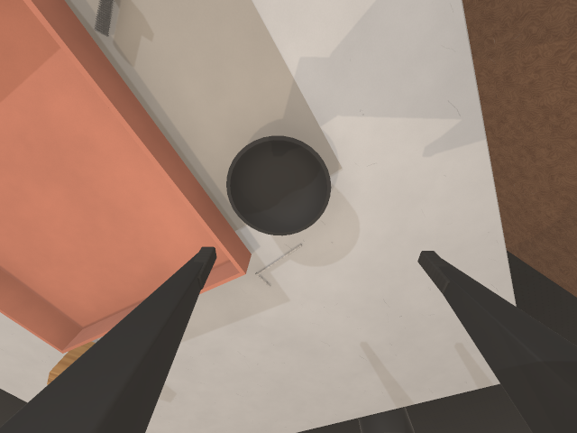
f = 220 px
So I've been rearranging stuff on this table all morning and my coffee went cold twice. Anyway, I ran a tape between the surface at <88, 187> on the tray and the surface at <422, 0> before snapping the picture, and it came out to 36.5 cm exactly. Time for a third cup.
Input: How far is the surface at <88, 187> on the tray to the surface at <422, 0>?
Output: 36.5 cm
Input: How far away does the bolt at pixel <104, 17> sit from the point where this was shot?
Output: 18 cm
